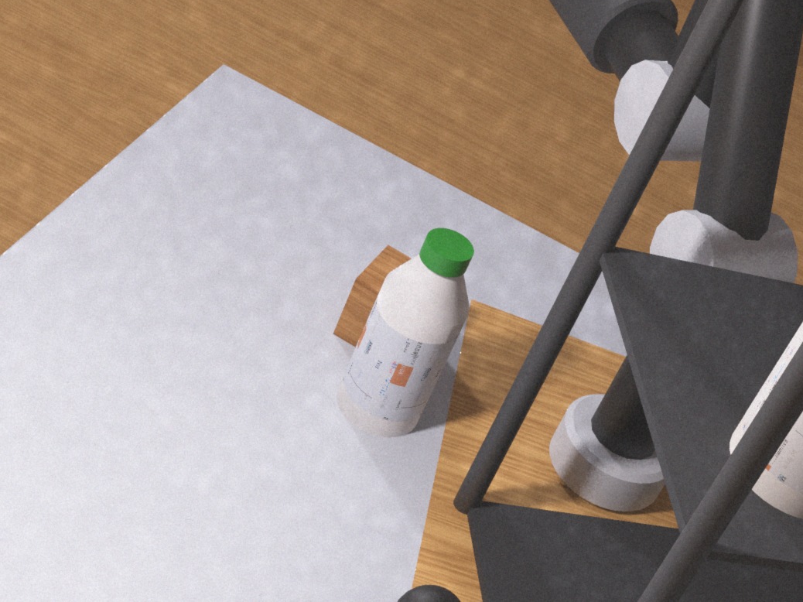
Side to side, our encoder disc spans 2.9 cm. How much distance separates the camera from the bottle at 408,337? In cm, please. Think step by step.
Actual span ≈ 5.3 cm
Endpoints: (371, 313), (450, 350)
Span in the image = √((450 - 371)² + (350 - 313)²) = 87 px
Focal length ≈ 1720 px
Distance from the camera = focal length · actual span / span in the image = 1720 · 5.3 / 87 = 104.8 cm
